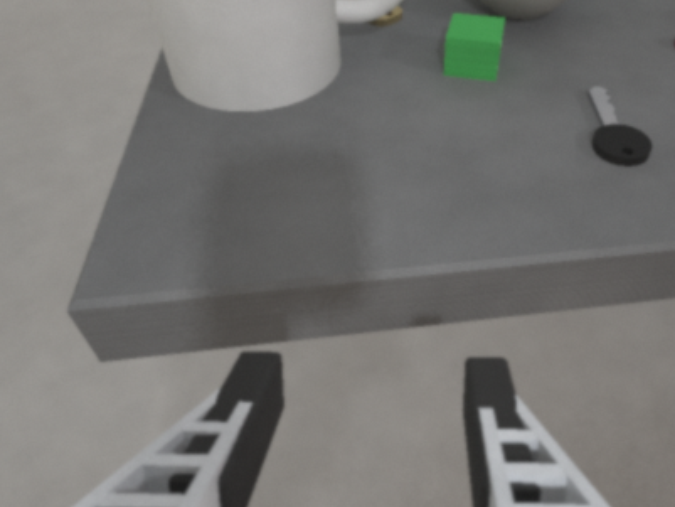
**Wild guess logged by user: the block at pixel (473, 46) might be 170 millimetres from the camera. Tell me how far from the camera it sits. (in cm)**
About 22.4 centimetres.

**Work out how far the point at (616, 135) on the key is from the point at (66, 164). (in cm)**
About 121.4 centimetres.

